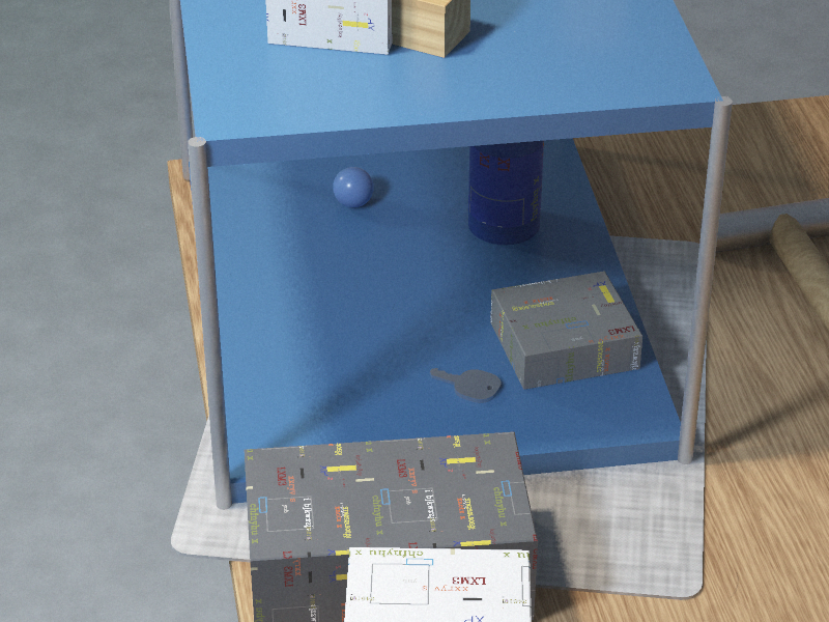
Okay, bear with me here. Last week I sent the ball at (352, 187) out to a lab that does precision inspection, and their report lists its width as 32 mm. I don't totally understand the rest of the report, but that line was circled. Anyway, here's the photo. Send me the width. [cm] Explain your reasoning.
Real size = 3.2 cm (given)
So the width is 3.2 cm.
